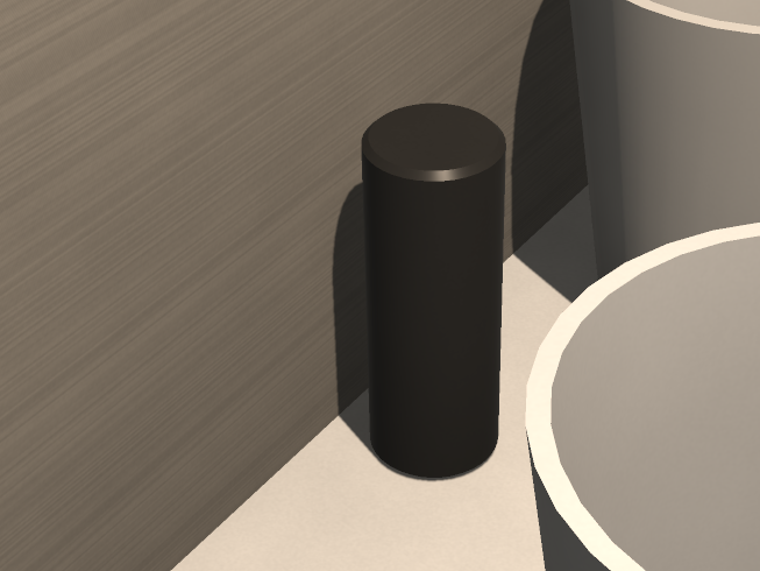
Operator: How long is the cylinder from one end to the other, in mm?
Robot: approximately 73 millimeters
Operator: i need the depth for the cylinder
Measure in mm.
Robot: approximately 314 millimeters
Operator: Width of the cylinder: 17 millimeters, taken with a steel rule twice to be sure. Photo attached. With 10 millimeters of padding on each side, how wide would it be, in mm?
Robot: 37 millimeters
